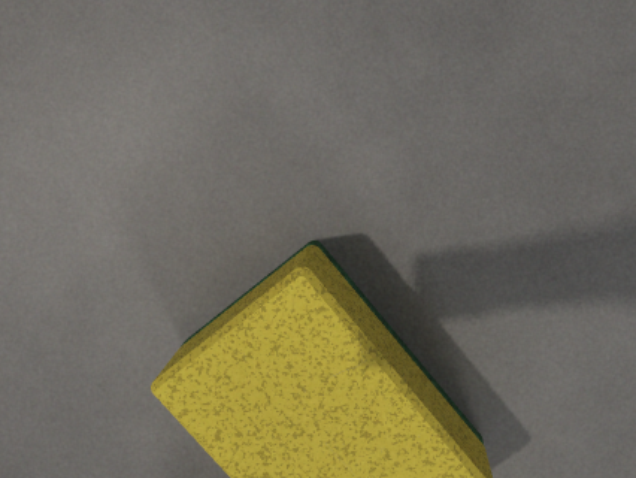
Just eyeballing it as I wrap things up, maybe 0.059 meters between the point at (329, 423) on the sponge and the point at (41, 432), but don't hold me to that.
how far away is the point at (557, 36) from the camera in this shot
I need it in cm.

20.9cm.

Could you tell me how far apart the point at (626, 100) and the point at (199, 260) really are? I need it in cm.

13.6cm.

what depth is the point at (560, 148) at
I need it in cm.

21.5cm.

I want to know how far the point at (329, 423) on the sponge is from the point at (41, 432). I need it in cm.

10.7cm.

